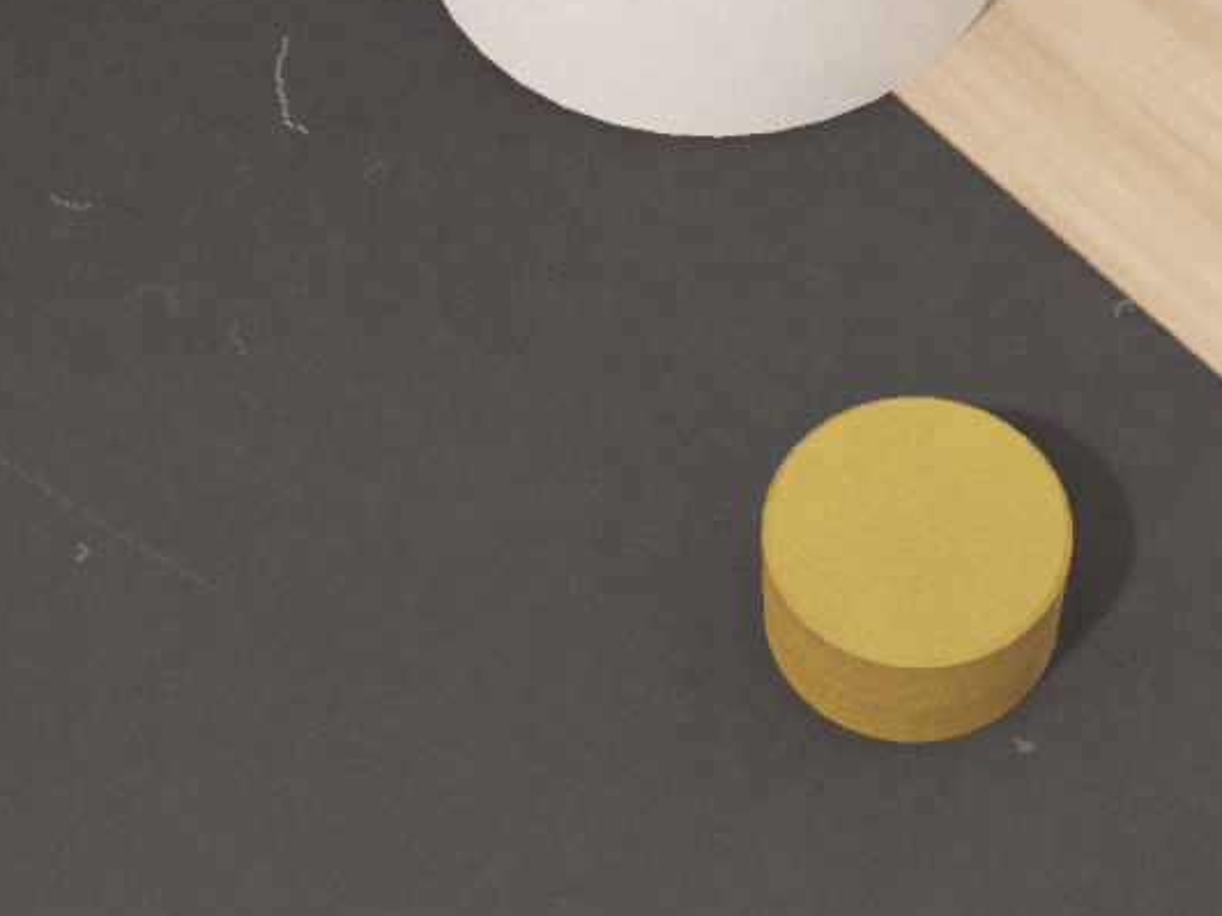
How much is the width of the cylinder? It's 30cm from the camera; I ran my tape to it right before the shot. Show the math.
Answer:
Depth = 30.0 cm (as stated)
Endpoints: (762, 569), (1066, 569)
Size in the image = 1066 - 762 = 304 px
Focal length ≈ 2690 px
True size = depth * size in the image / focal length = 30.0 * 304 / 2690 = 3.4 cm
